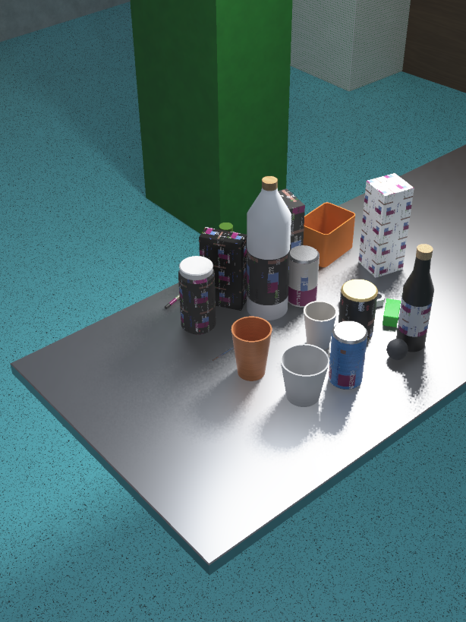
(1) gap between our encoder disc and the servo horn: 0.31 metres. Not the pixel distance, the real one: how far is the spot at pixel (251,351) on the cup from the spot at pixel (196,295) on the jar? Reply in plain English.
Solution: Straight-line distance, the spot at pixel (251,351) on the cup to the spot at pixel (196,295) on the jar: 0.18 metres.
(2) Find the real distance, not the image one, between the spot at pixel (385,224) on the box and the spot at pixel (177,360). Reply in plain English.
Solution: The distance from the spot at pixel (385,224) on the box to the spot at pixel (177,360) is 0.54 metres.
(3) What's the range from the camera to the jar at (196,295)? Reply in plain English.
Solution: The jar at (196,295) is at a depth of 1.72 metres.
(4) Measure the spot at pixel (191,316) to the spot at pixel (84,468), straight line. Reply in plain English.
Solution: The direct distance between the spot at pixel (191,316) and the spot at pixel (84,468) works out to 0.91 metres.
